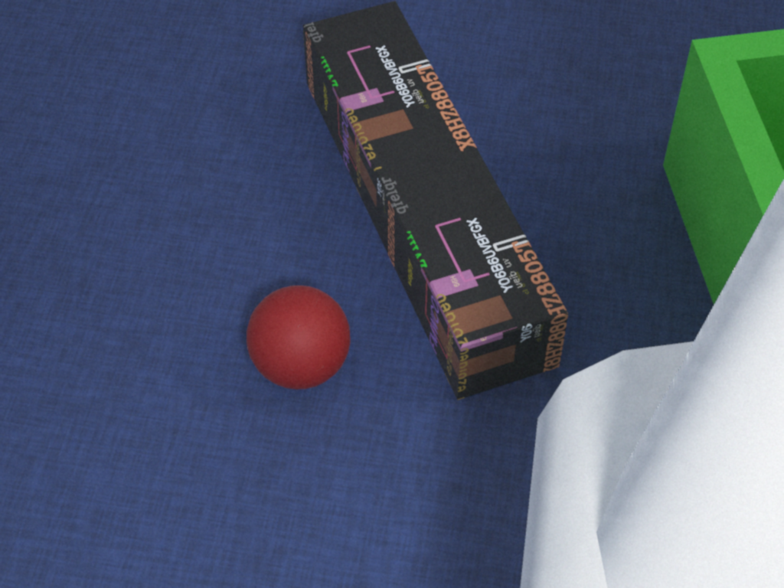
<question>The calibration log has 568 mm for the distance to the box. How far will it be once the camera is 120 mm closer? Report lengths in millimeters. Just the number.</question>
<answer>448</answer>
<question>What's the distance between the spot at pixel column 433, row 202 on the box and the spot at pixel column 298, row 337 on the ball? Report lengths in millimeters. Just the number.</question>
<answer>81</answer>
